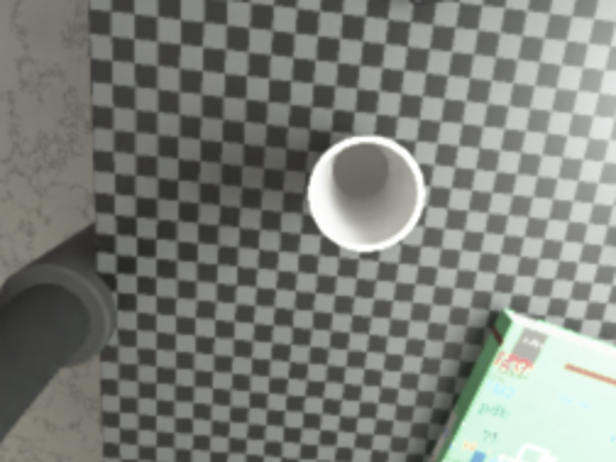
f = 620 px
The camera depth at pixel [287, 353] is 0.523m.
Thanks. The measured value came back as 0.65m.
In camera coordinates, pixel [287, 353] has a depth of 0.65m.
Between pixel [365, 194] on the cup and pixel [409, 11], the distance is 0.164m.
